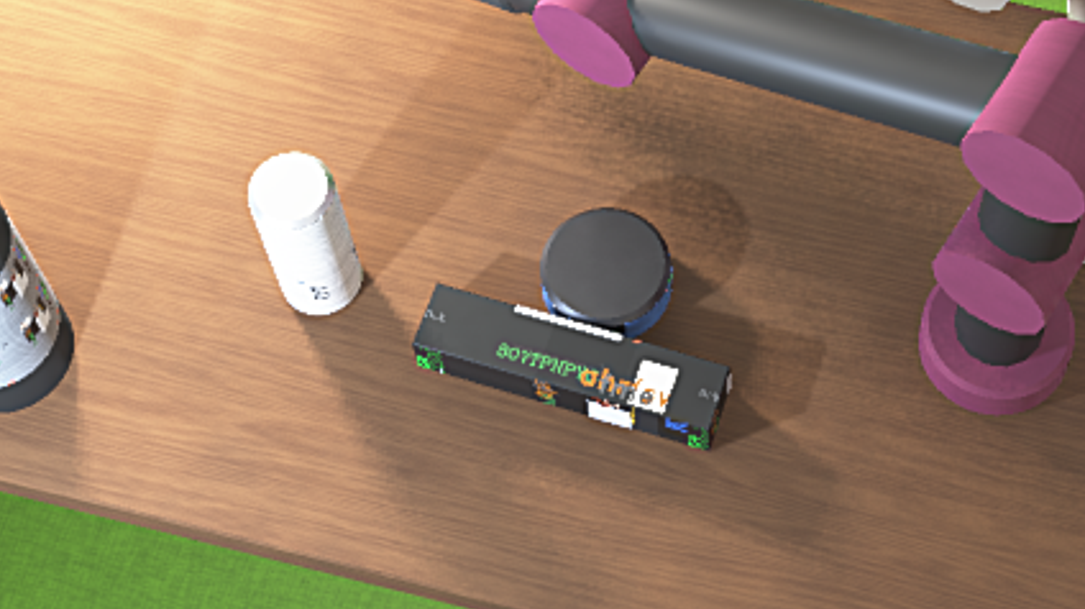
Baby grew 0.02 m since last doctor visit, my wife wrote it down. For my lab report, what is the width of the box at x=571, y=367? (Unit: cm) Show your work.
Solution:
Depth ~ 147.6 cm
Opposite edges: (559, 405), (582, 326)
Size in the image = sqrt((582 - 559)**2 + (405 - 326)**2) = 82 px
Focal length ~ 2340 px
Actual size = depth * size in the image / focal length = 147.6 * 82 / 2340 = 5.2 cm
